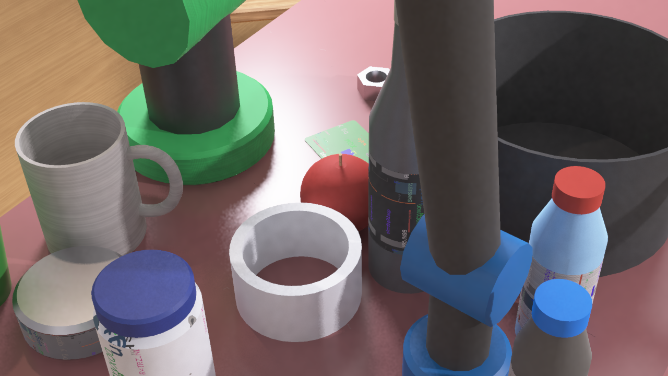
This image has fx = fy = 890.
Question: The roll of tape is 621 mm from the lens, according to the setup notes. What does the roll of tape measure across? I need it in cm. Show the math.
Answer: Depth: about 62.1 cm, as given
Edges: (231, 272), (361, 272)
Size in the image = 361 - 231 = 130 px
True size = depth * size in the image / focal length = 62.1 * 130 / 890 = 9.1 cm
